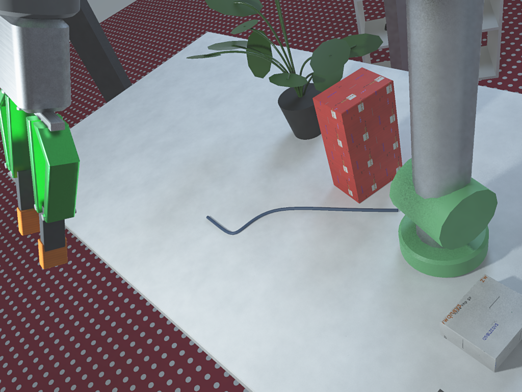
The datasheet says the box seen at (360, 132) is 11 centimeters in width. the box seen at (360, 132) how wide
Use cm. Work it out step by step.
True size = 11.0 cm (as stated)
No estimate is needed, so the answer is 11.0 cm.
